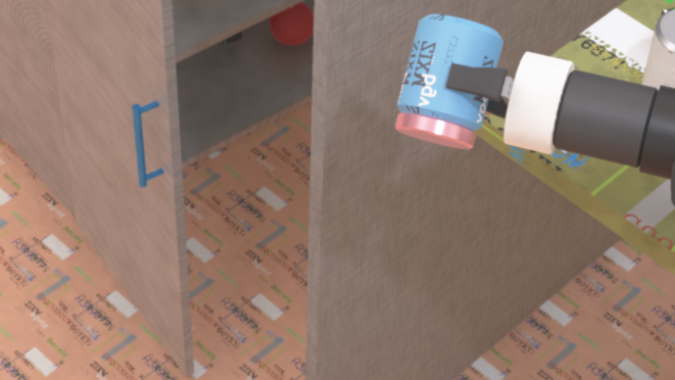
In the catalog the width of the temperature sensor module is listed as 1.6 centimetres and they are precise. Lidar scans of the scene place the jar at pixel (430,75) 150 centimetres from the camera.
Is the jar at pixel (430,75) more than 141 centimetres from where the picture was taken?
yes

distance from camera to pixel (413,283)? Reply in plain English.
Pixel (413,283) is at a depth of 240 centimetres.

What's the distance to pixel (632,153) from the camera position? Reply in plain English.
Pixel (632,153) is at a depth of 147 centimetres.

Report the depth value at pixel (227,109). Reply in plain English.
Along the camera's viewing axis, pixel (227,109) is 311 centimetres out.

